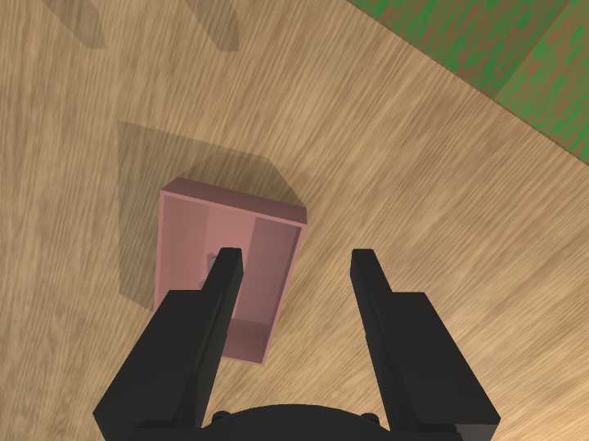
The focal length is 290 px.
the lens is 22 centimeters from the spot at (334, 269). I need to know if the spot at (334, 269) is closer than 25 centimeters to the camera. Yes
